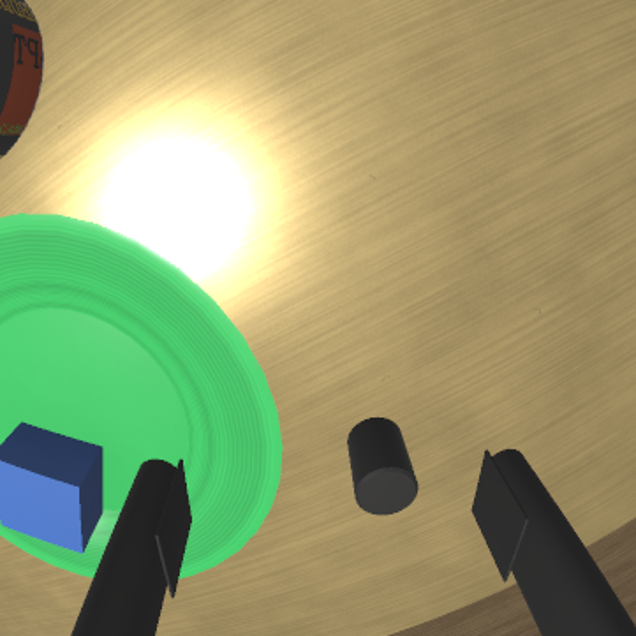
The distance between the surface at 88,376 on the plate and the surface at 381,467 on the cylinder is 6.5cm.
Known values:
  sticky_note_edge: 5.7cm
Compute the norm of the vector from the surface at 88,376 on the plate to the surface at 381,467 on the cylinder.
6.5cm

